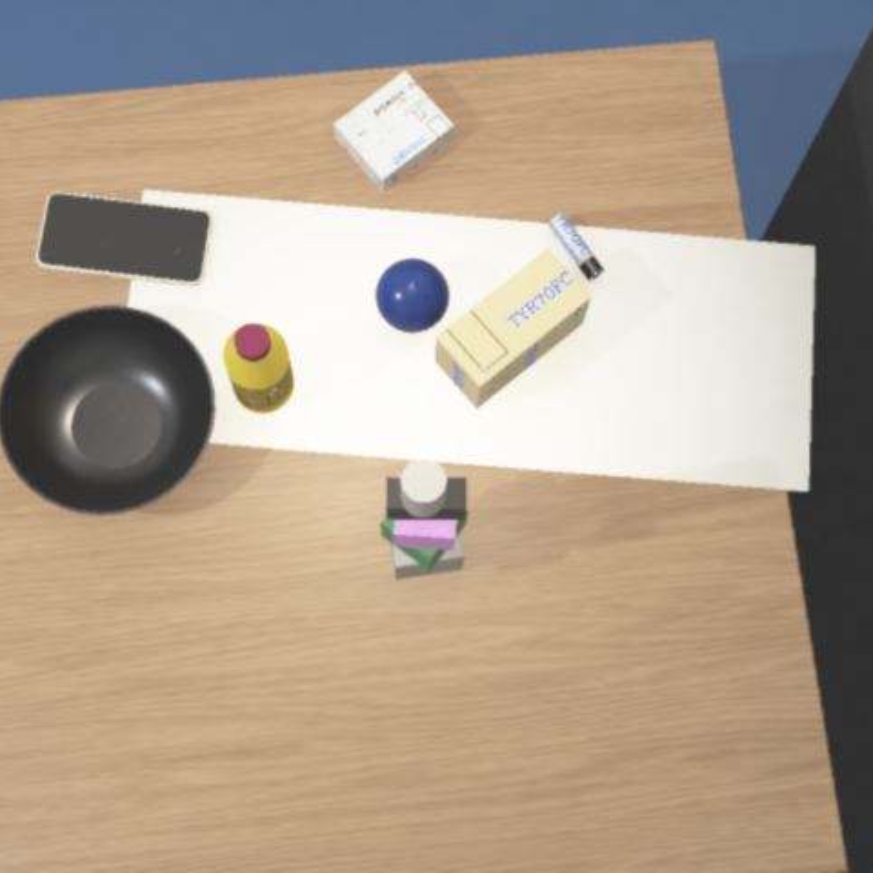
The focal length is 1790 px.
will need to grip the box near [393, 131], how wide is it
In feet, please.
0.3

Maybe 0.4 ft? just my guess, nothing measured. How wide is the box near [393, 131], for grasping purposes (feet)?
0.3

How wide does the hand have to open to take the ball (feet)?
0.2

